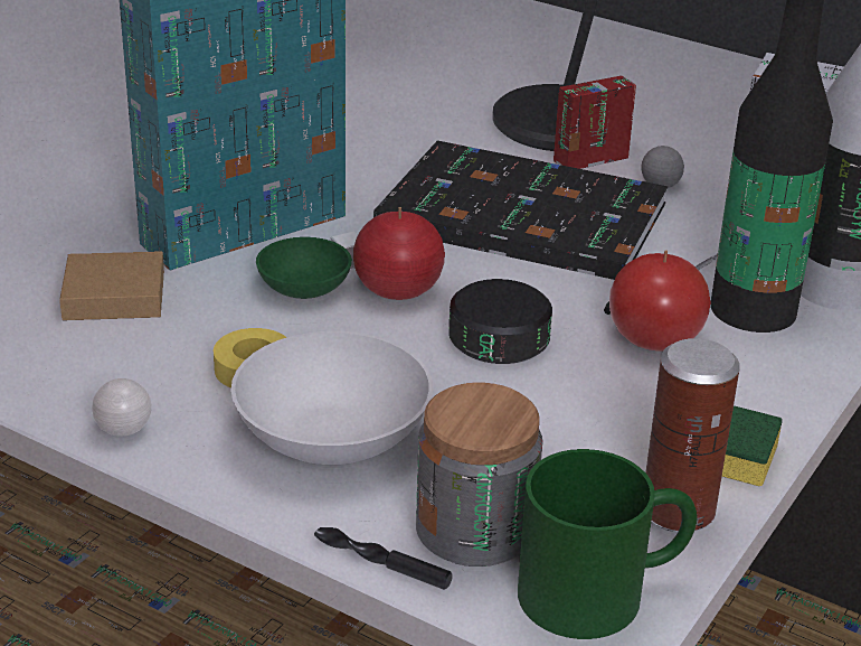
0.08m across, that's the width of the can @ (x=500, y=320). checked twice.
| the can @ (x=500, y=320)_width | 0.08m. |
